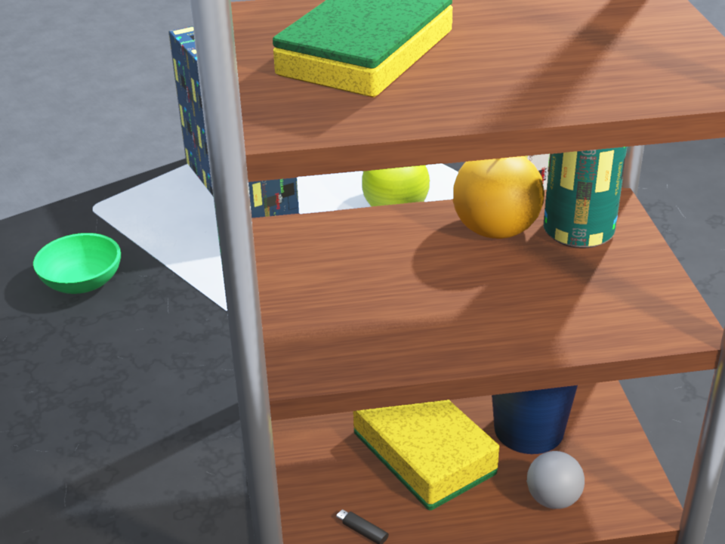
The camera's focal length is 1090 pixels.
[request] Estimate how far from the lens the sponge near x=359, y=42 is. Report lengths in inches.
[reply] Roughly 24.4 inches.
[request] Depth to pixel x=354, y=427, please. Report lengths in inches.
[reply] Roughly 34.9 inches.
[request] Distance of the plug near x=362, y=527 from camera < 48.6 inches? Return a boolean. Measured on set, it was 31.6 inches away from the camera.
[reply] True
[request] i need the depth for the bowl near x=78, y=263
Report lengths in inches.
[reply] Roughly 43.8 inches.
